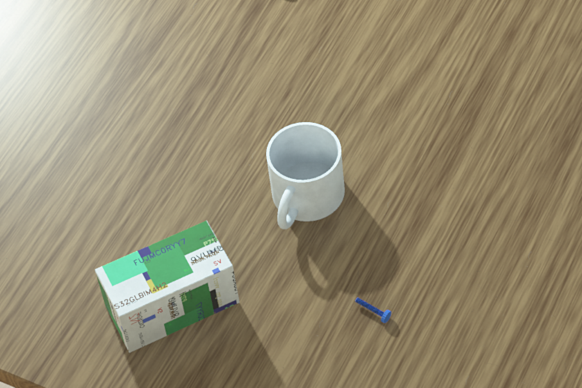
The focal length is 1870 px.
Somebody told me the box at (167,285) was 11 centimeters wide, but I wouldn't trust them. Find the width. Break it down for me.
Distance ≈ 196.4 cm
Edges: (109, 312), (228, 258)
Size in the image = √((228 − 109)² + (312 − 258)²) = 131 px
Real size = distance × size in the image ÷ focal length = 196.4 × 131 ÷ 1870 = 13.8 cm
